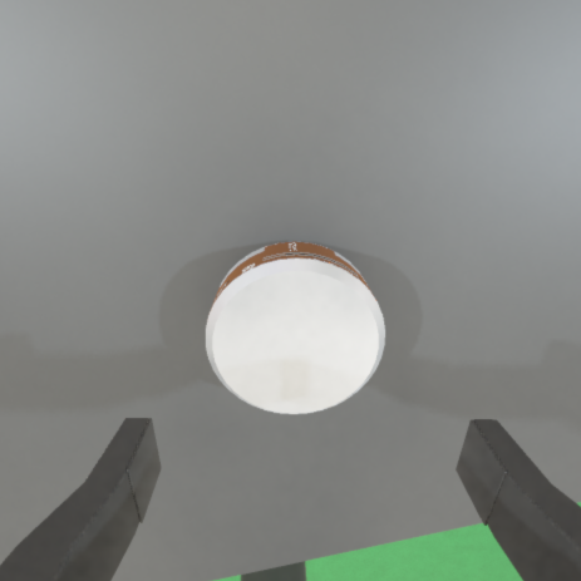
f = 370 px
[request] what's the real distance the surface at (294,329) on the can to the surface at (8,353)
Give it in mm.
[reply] Looks like 172 millimetres.
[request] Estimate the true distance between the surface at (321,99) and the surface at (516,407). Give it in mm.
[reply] Approximately 211 millimetres.
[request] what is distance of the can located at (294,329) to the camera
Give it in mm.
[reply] The camera is 169 millimetres from the can located at (294,329).
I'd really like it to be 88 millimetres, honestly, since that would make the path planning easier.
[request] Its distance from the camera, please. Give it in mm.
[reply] The depth is 169 millimetres.
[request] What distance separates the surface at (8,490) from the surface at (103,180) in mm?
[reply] Just about 240 millimetres.
